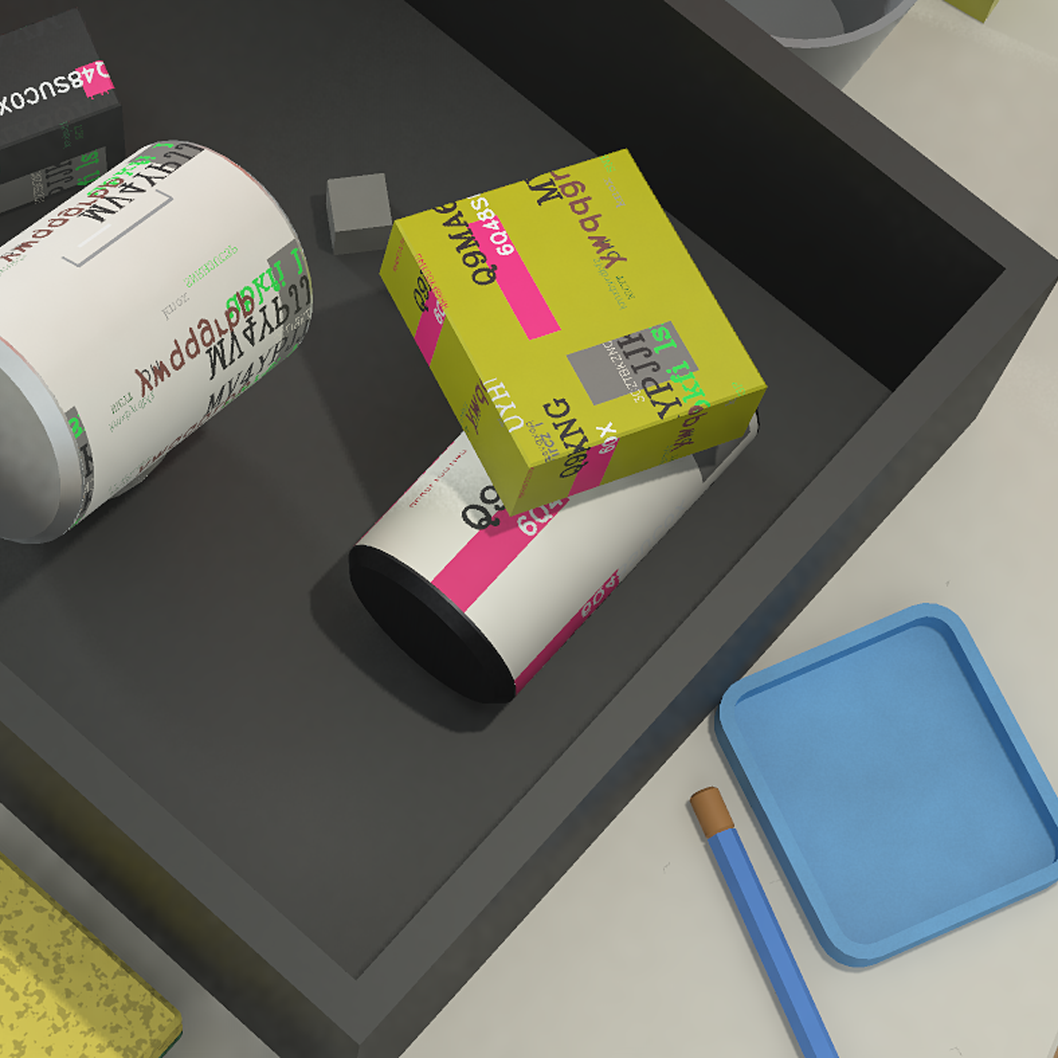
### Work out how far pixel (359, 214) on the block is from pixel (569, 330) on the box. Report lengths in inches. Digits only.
5

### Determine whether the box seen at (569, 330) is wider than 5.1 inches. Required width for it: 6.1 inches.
no

